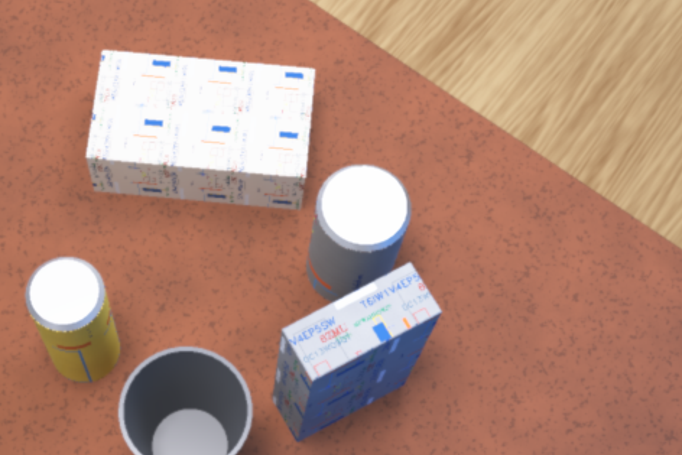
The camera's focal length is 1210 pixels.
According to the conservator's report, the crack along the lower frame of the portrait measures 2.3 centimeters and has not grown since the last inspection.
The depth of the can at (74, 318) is 79.9 centimeters.
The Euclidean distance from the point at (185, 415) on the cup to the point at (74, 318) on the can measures 15.1 centimeters.
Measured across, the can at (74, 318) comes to 4.8 centimeters.
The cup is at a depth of 91.2 centimeters.
